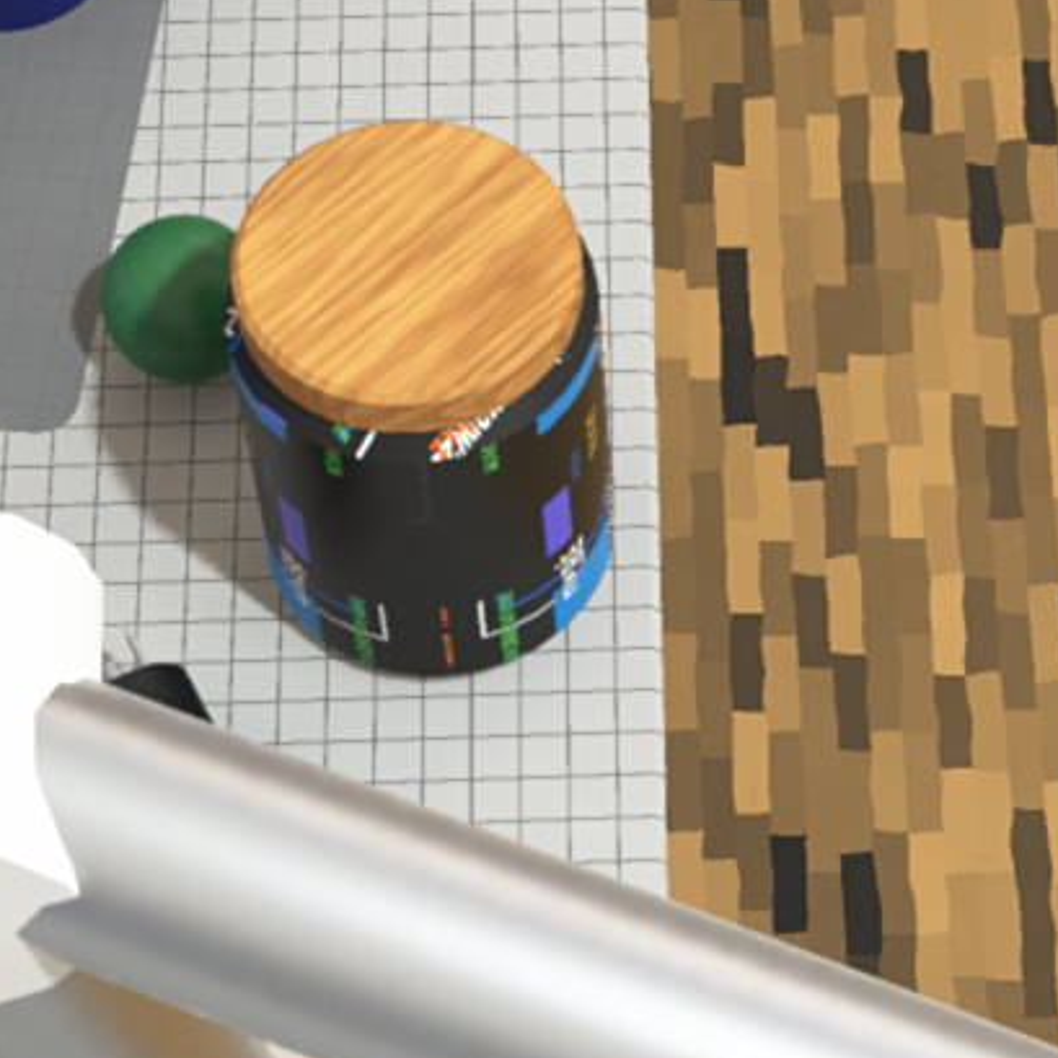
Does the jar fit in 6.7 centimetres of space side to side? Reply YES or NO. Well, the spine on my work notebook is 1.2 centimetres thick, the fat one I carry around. NO
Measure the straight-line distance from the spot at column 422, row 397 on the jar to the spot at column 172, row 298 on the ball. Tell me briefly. Around 13.8 centimetres, point to point.
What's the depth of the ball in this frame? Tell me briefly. 110.9 centimetres or so.
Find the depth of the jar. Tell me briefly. Somewhere near 99.6 centimetres.
